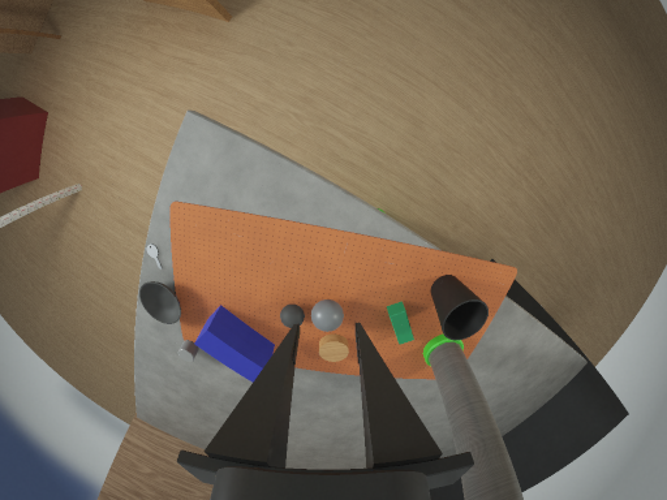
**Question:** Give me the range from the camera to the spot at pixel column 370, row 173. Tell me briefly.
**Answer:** 127.7 centimeters from the camera.

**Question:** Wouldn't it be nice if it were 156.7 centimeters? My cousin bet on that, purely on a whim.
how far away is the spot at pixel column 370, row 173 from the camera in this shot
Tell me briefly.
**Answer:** Looks like 127.7 centimeters.

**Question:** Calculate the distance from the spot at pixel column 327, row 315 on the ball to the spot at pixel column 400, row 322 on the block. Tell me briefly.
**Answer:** Estimated: 13.3 centimeters.

